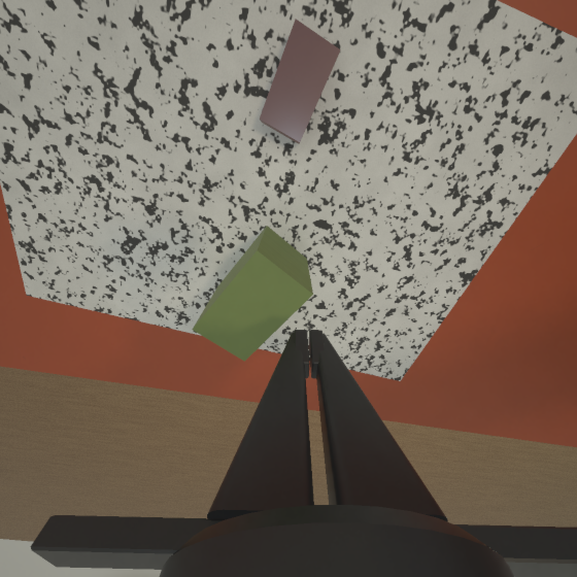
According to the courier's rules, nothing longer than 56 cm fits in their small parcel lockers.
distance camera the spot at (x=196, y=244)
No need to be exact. 20 cm.
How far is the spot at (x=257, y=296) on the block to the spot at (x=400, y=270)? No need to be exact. 14 cm.
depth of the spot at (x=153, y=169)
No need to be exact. 18 cm.
